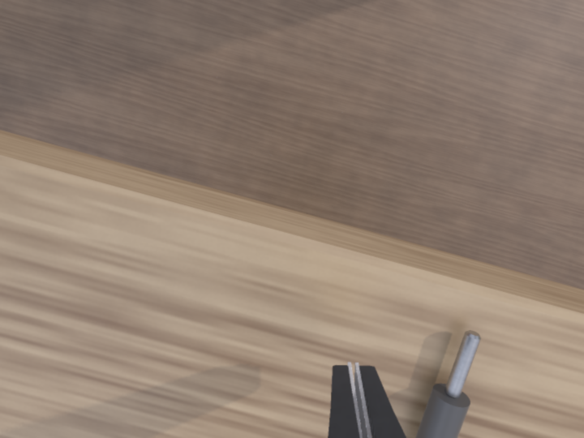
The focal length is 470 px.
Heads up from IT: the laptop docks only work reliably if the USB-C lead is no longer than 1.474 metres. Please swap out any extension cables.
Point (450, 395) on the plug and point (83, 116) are 0.84 metres apart.
